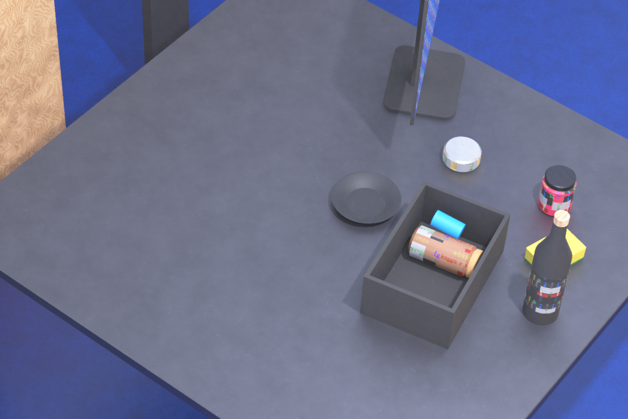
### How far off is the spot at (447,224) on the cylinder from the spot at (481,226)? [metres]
0.09 metres

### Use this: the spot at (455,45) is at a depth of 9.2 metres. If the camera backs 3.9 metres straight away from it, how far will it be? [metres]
13.1 metres

